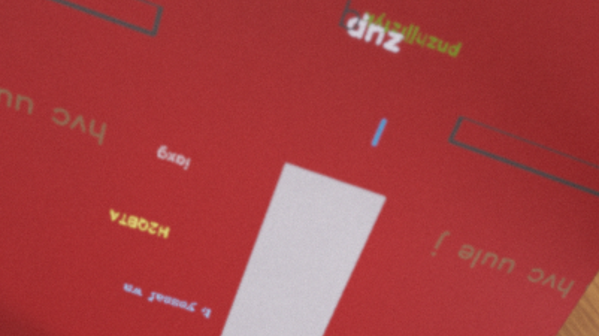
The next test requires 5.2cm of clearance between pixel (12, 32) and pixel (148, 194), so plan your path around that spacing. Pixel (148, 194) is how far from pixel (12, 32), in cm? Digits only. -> 2.7
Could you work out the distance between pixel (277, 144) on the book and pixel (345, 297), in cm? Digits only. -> 2.7
